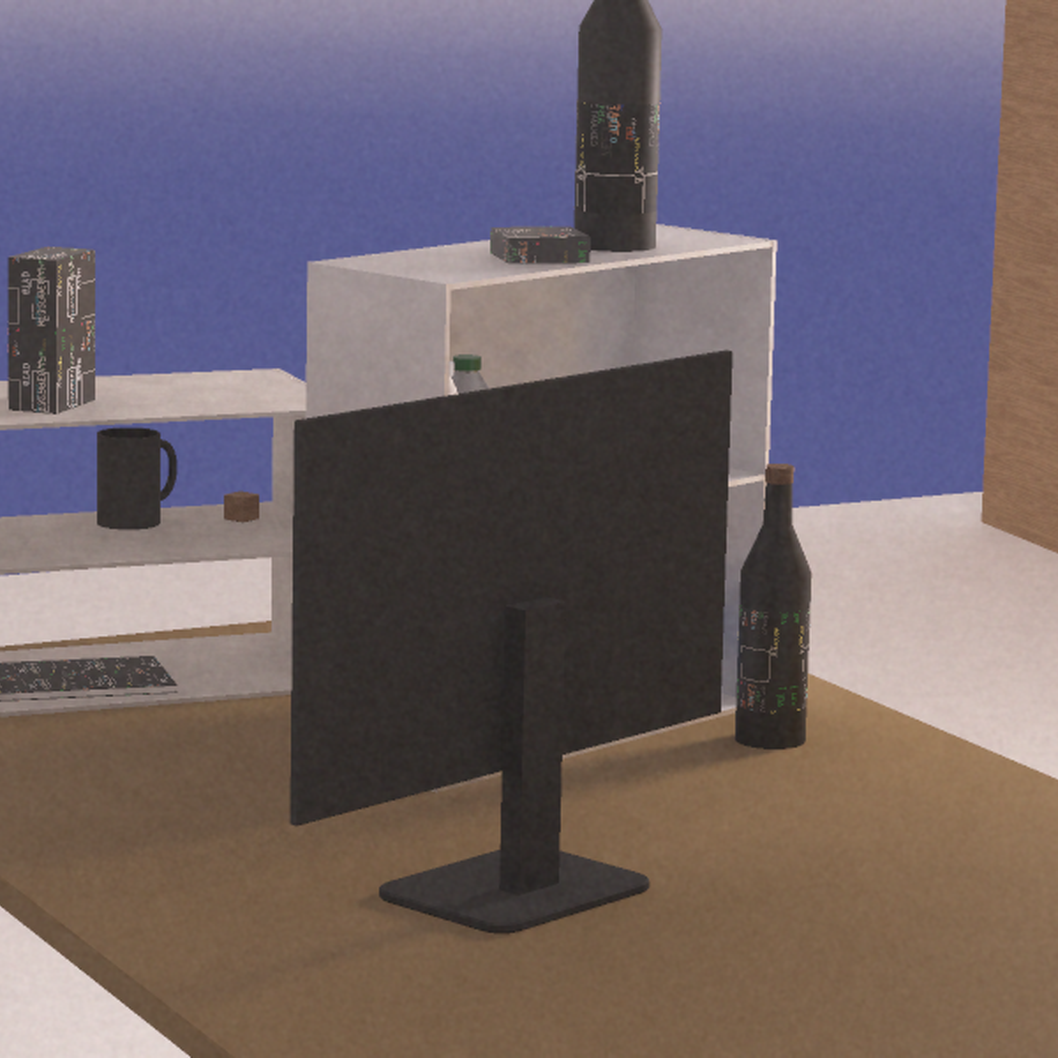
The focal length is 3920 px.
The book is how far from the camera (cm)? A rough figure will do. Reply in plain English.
Around 436 cm.
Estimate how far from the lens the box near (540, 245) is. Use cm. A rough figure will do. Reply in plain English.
404 cm from the camera.
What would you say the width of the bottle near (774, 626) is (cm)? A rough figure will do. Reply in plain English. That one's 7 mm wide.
It looks closer to 7 cm, so I'd double-check that 7 mm.
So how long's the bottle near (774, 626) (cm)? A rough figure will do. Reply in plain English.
Maybe 30 cm.
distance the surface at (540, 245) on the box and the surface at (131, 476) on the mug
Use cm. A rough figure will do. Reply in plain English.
Roughly 64 cm.
